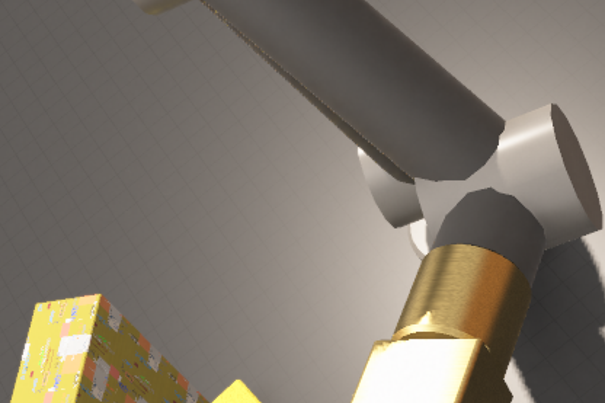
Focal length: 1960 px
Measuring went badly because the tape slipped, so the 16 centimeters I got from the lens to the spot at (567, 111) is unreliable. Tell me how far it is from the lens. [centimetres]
163
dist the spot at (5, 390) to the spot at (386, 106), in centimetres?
70
